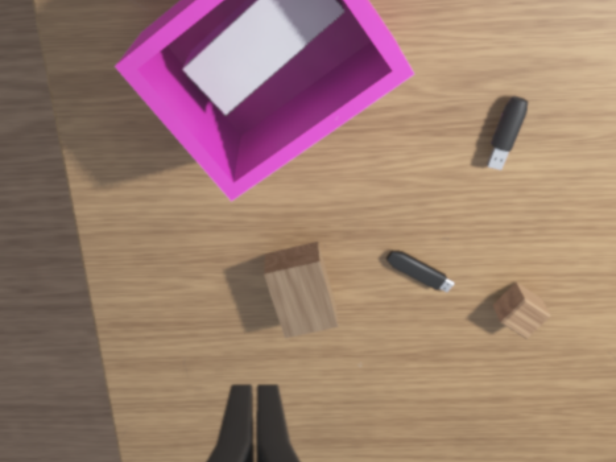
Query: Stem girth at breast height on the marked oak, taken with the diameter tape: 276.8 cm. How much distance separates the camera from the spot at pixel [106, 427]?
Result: 159.9 cm
